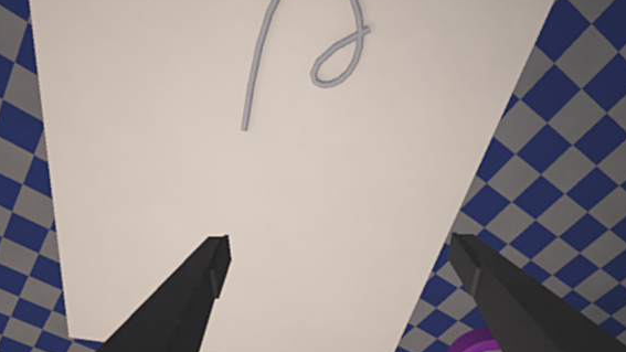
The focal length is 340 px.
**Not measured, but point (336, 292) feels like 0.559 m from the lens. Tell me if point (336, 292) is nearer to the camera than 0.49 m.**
Yes

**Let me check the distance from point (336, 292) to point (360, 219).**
Estimated: 0.097 m.

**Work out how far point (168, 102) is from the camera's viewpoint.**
I'd estimate 0.289 m.

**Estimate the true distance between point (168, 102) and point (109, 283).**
Around 0.216 m, point to point.

